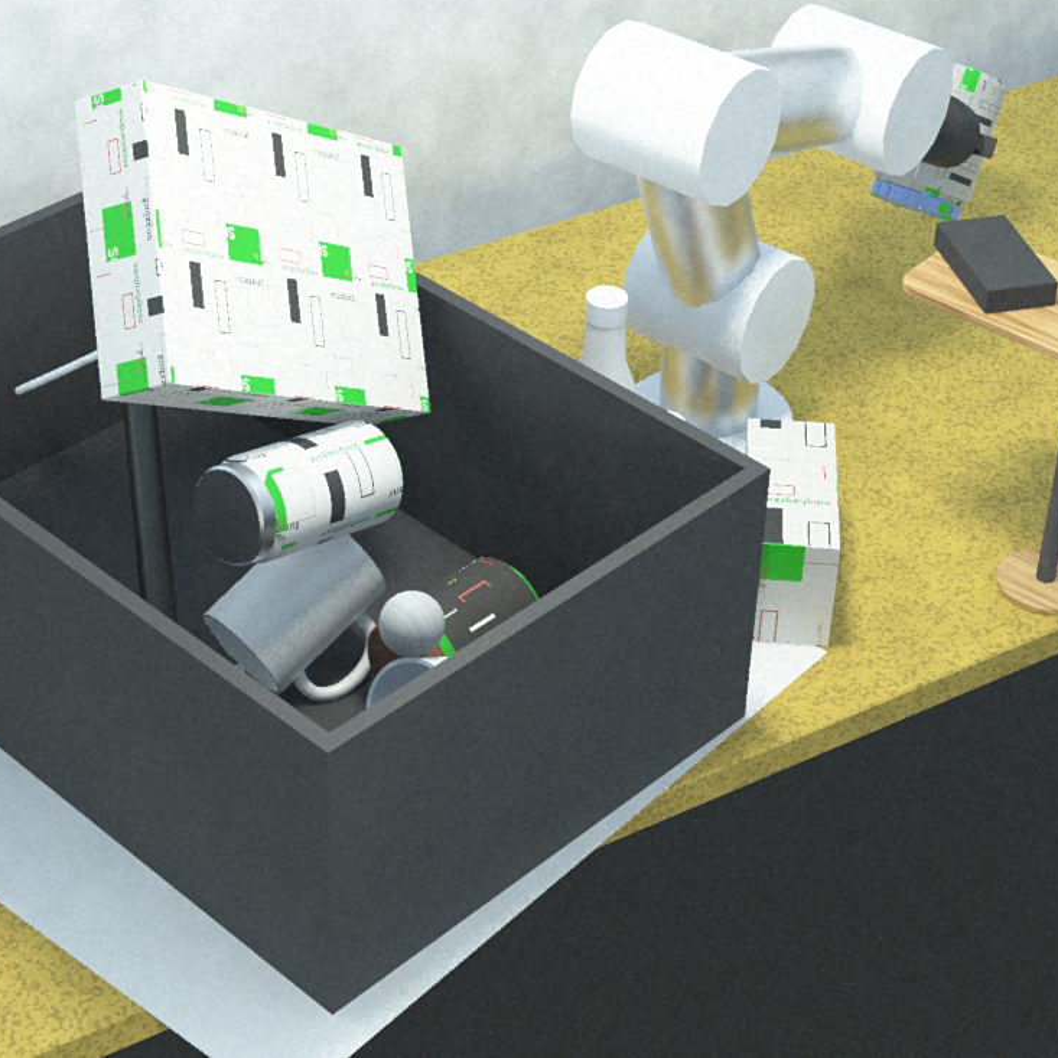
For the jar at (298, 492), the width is 0.07 meters.
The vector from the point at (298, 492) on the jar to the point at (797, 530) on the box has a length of 0.38 meters.
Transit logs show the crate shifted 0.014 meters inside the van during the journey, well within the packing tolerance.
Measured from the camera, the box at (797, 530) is 1.9 meters away.
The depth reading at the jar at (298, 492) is 1.75 meters.
